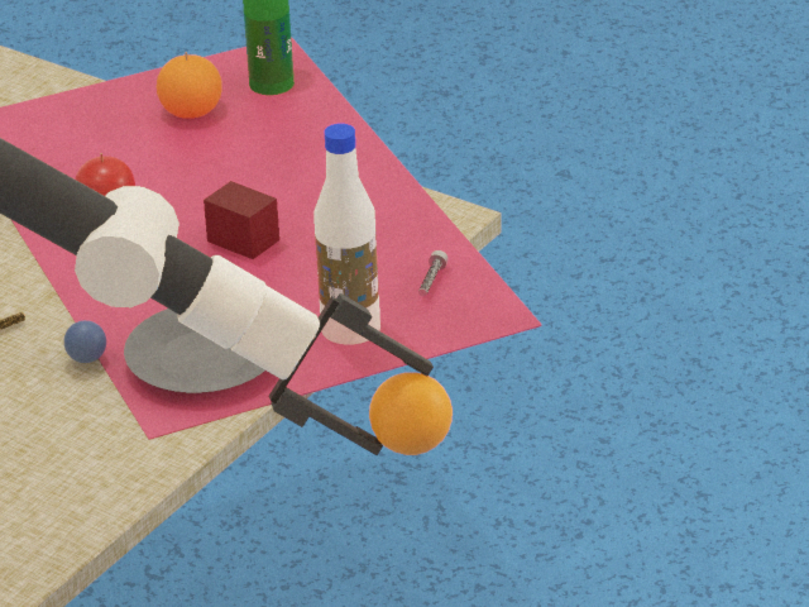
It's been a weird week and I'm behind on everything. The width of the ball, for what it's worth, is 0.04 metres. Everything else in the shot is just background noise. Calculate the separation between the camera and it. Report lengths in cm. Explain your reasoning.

Physical span = 4.0 cm (as stated)
Opposite edges: (63, 341), (105, 341)
Apparent span = 105 - 63 = 42 px
Focal length ~ 2860 px
Depth = focal length * physical span / apparent span = 2860 * 4.0 / 42 = 272.4 cm
